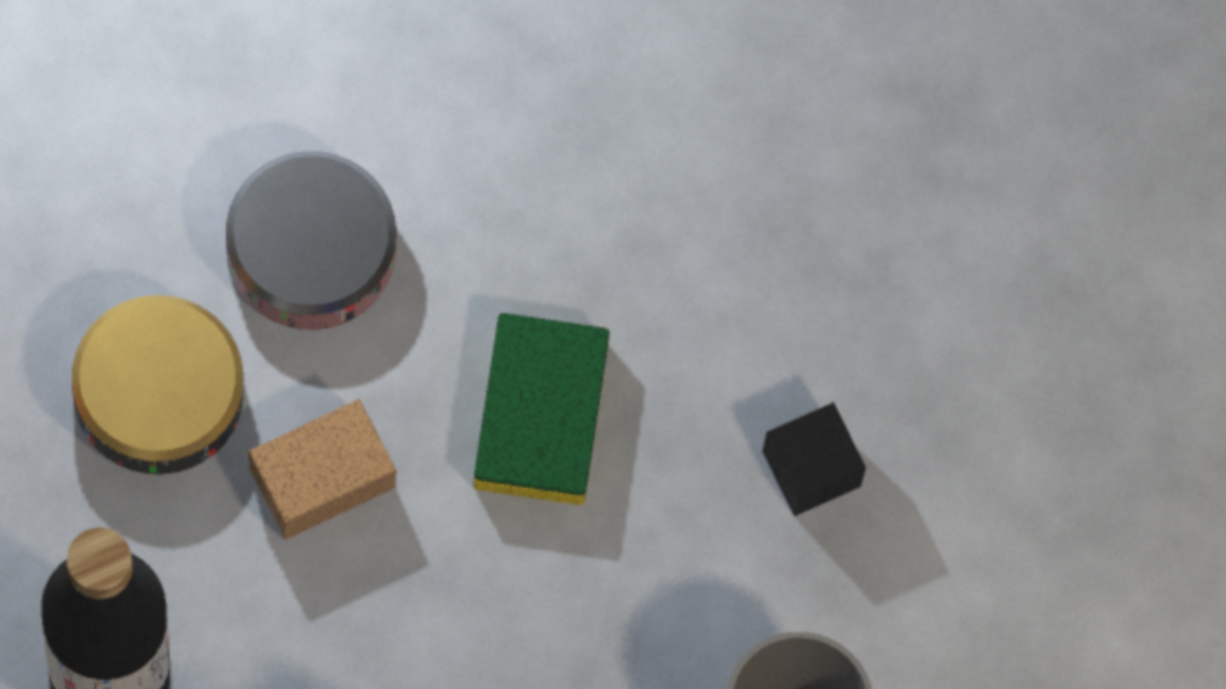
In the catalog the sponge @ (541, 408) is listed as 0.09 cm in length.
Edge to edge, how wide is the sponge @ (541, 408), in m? about 0.06 m
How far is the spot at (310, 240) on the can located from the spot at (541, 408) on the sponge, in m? about 0.14 m
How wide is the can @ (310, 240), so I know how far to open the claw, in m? about 0.08 m
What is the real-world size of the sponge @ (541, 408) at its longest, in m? I think there's been a mix-up: it looks like 0.09 m, not 0.09 cm.
